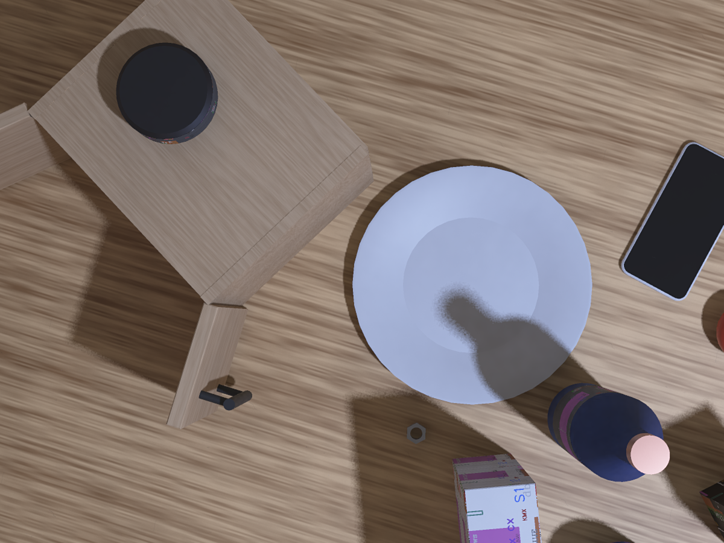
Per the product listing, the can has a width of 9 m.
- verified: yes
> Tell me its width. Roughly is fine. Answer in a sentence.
About 9 cm, going by the photo. Is 9 m a typo?
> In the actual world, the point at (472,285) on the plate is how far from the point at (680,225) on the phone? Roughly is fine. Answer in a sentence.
It's about 23 cm.
